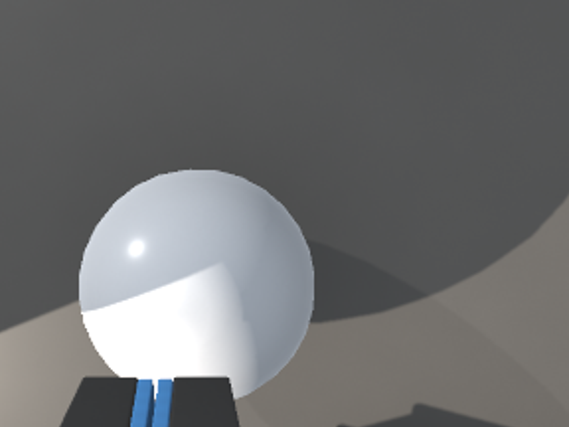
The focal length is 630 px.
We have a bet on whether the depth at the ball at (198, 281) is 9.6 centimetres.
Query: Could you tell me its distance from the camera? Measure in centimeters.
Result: 12.4
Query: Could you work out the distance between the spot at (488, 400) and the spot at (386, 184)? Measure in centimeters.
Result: 6.6
